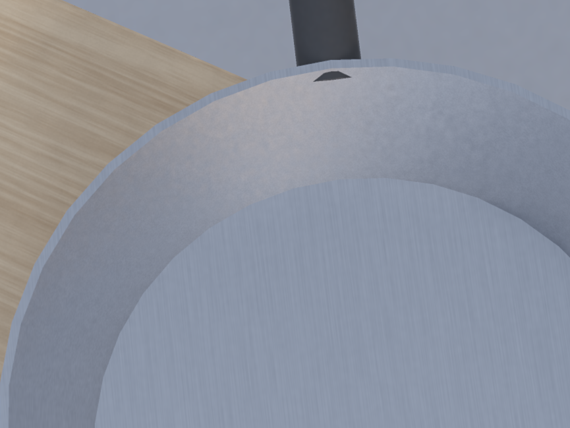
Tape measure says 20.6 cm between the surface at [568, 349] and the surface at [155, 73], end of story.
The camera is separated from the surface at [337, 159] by 101.3 cm.
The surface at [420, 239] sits 101 cm from the camera.
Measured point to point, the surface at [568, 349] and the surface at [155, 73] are 20.6 cm apart.
